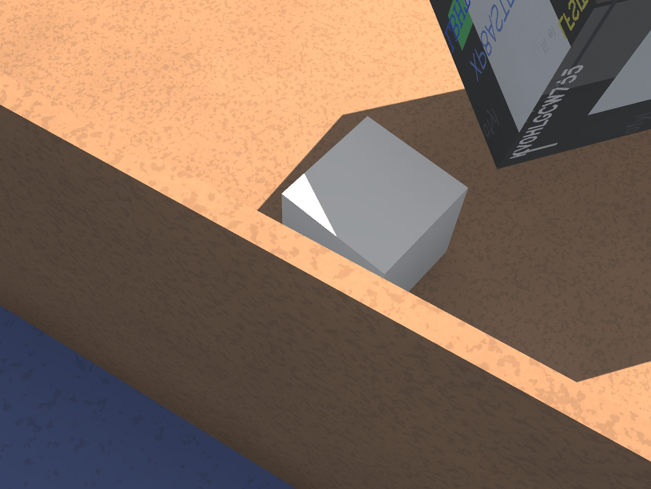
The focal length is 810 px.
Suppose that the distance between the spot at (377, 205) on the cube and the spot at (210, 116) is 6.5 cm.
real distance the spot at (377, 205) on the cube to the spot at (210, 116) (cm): 6.5
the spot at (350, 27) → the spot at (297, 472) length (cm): 12.7
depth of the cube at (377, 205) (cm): 16.7
